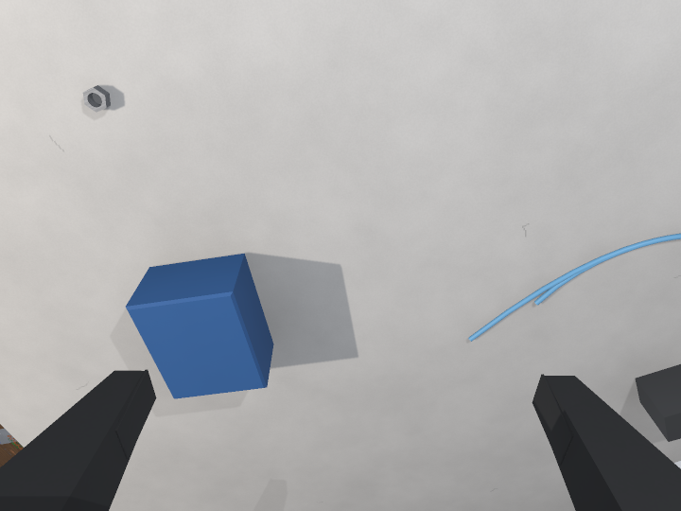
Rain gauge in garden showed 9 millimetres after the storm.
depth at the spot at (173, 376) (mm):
254
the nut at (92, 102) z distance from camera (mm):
209
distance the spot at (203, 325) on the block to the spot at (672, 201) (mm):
257
